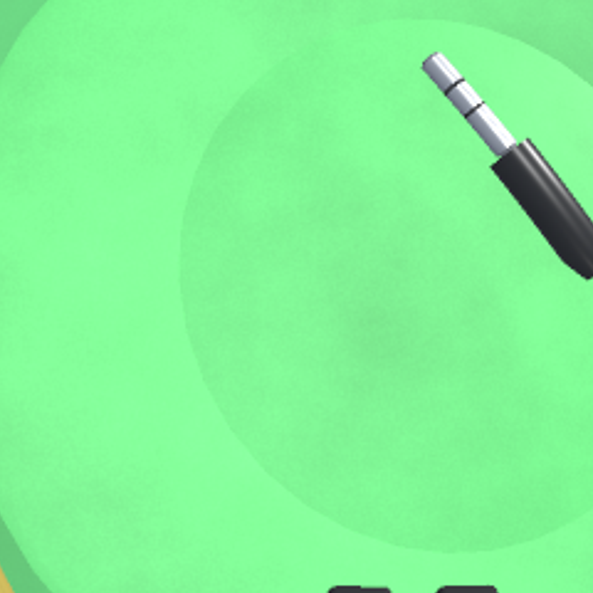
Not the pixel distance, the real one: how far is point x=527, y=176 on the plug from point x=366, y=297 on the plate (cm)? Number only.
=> 4.7
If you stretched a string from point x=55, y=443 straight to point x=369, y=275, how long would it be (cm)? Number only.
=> 7.7
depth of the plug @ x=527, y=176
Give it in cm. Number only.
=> 15
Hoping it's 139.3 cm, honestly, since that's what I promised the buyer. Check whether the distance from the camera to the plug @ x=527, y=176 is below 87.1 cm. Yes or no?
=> Yes
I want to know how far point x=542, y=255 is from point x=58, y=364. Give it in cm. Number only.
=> 11.5
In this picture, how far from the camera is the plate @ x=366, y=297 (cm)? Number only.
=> 15.1
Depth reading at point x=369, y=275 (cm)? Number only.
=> 15.2
